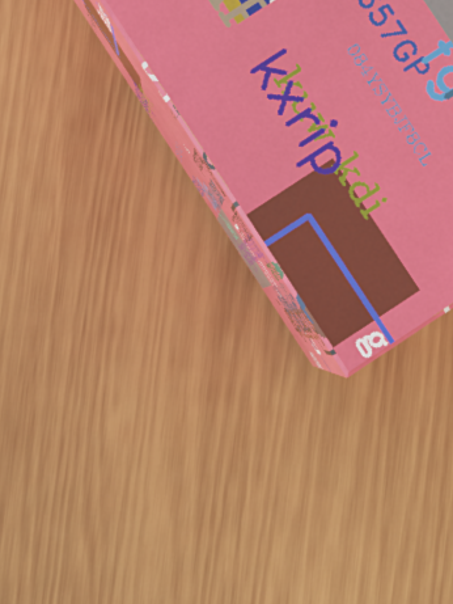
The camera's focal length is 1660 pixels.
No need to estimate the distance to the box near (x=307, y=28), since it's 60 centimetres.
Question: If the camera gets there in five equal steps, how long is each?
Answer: 12 centimetres

